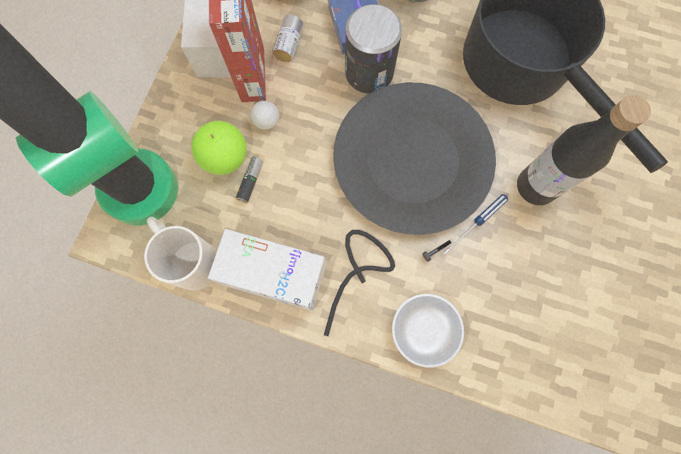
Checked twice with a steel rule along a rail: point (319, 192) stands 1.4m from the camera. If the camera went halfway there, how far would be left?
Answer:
0.7m
